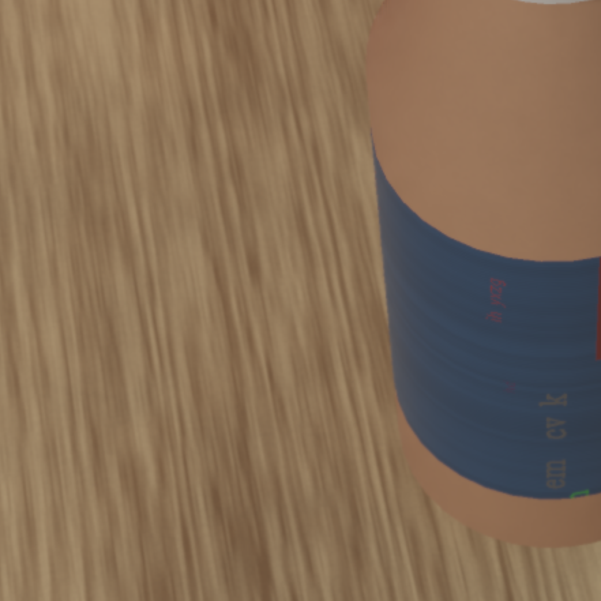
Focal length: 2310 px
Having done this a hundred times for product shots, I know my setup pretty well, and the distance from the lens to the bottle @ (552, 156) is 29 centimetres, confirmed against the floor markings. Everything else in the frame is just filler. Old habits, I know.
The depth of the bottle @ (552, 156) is 29 centimetres.
